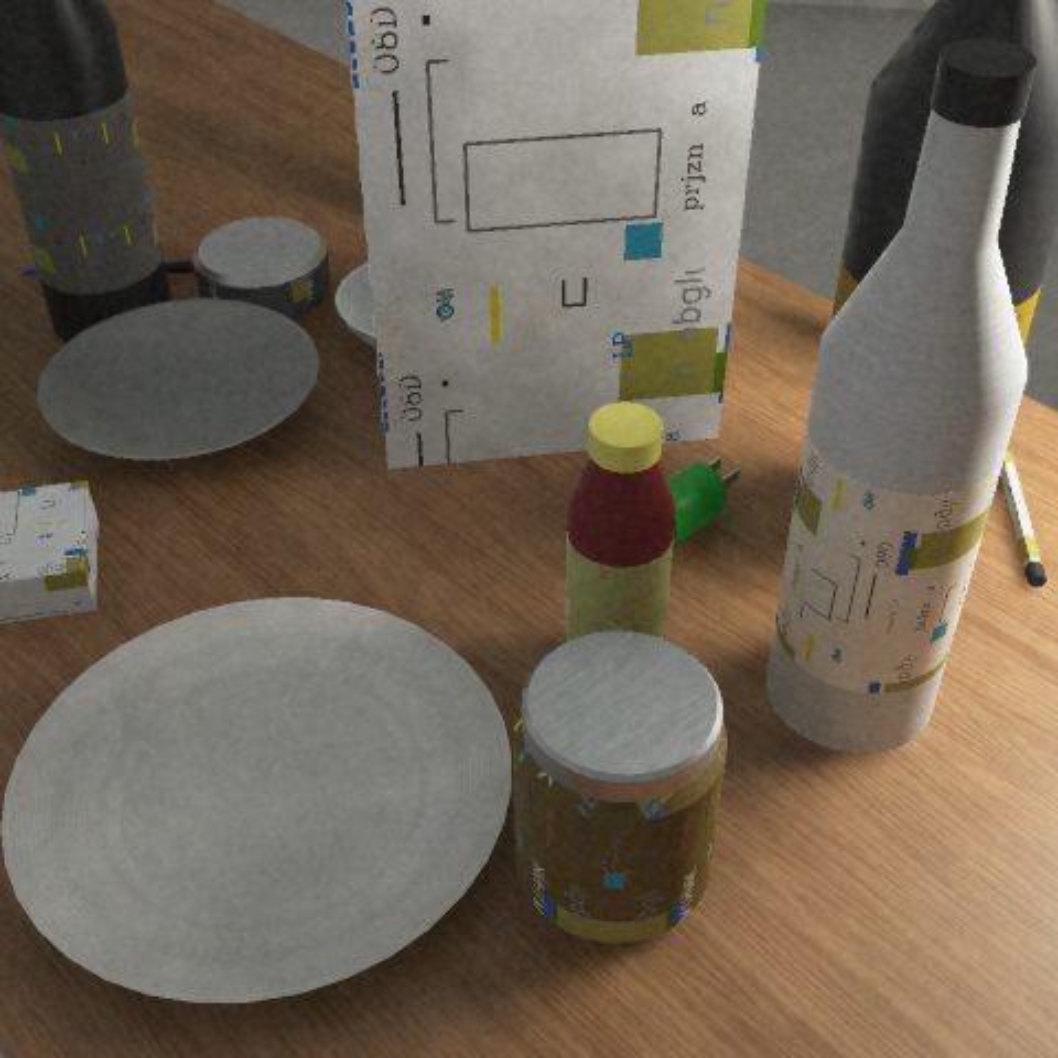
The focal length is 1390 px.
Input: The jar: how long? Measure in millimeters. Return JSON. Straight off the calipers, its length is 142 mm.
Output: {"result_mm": 142}
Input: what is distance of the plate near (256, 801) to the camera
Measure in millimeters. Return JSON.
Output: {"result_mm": 704}
